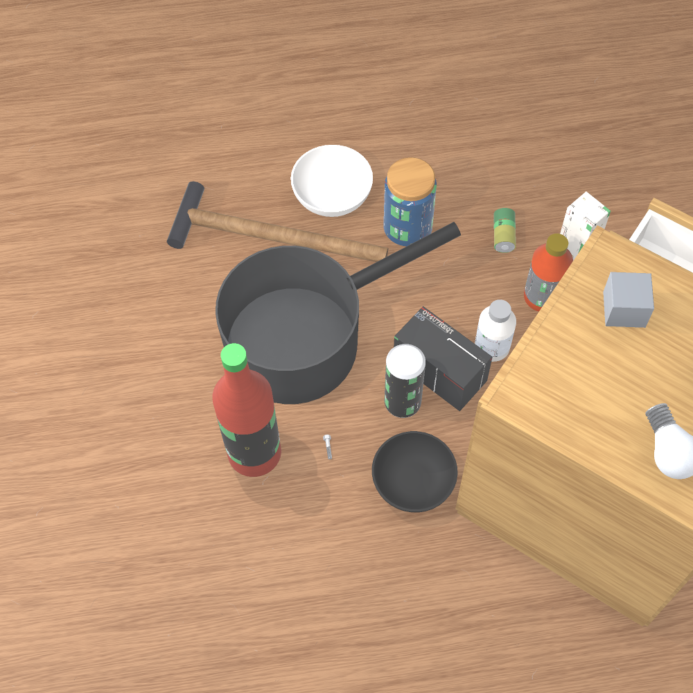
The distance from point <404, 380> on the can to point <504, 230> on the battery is 35.1 cm.
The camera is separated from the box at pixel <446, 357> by 160.3 cm.
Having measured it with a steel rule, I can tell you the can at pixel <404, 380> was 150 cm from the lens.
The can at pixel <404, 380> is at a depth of 150 cm.
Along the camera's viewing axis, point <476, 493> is 144.7 cm out.
